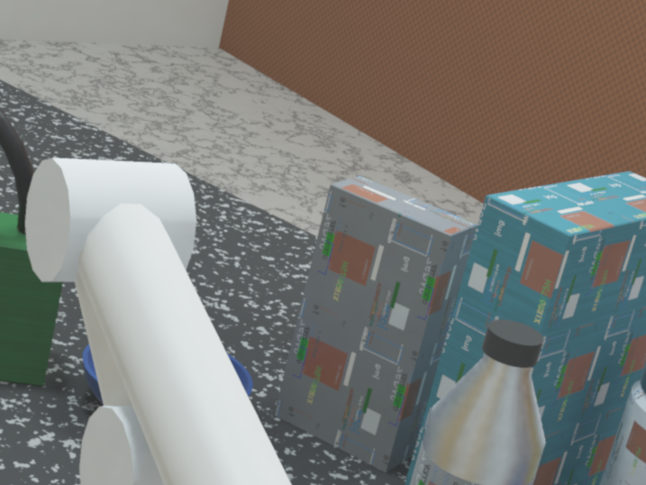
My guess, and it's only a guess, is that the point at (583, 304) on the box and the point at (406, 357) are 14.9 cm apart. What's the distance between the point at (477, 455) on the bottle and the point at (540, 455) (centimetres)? 3.9 cm
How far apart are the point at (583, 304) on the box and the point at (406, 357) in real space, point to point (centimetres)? 12.5 cm
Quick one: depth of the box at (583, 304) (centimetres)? 96.6 cm
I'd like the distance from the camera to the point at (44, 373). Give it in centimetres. 104.5 cm
